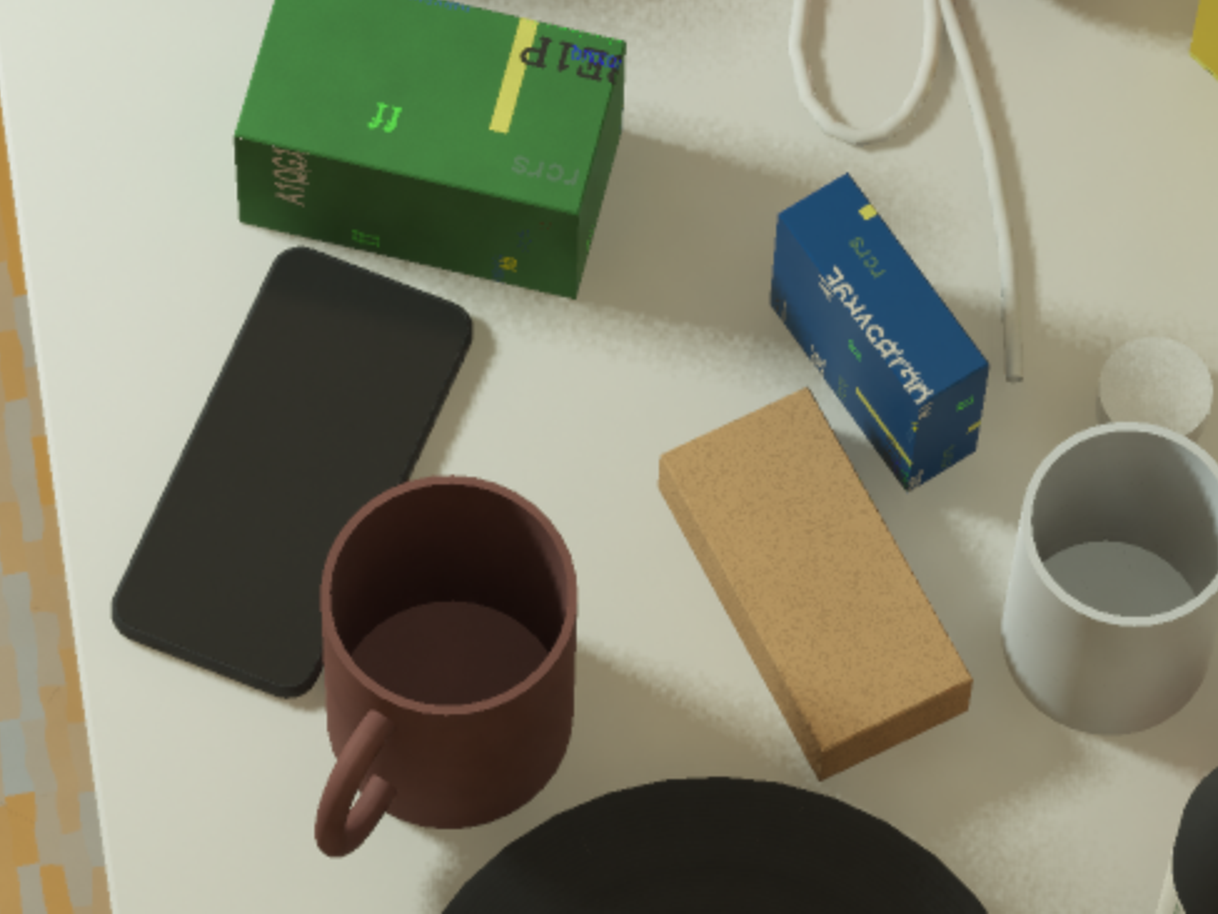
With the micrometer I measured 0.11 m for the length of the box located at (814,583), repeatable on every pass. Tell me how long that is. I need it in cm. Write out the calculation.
Real size ≈ 11.0 cm (as stated)
There's nothing to calculate: the length is 11.0 cm.
